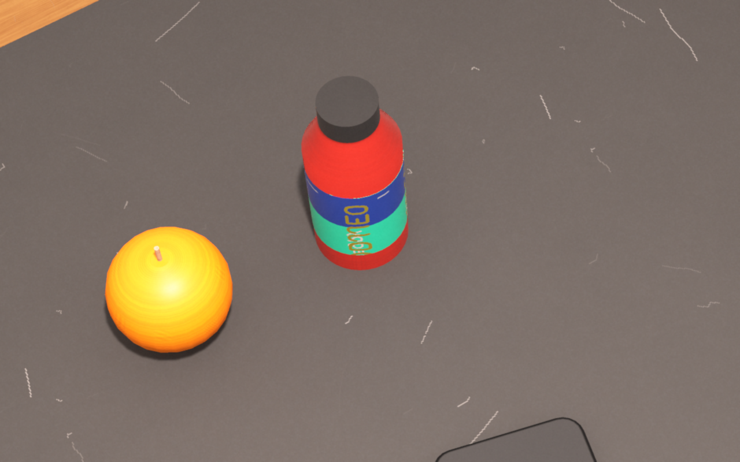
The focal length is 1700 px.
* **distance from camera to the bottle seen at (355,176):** 811 mm.
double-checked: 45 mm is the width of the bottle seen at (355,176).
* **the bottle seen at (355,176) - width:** 45 mm.
